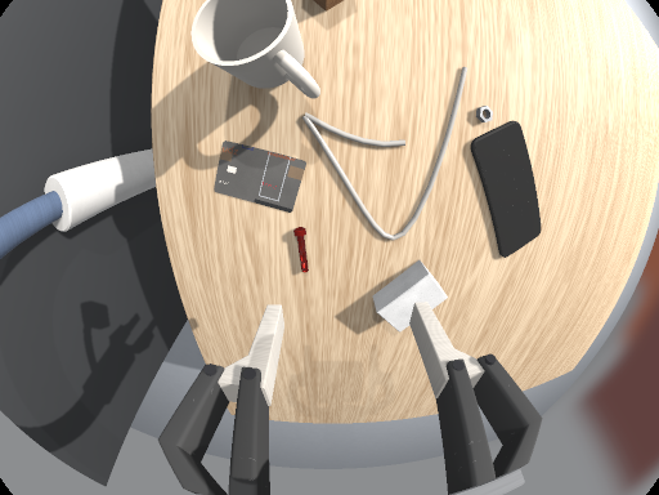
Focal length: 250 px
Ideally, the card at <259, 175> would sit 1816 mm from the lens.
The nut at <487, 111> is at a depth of 196 mm.
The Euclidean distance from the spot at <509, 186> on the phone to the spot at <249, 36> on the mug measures 310 mm.
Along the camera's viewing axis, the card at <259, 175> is 229 mm out.
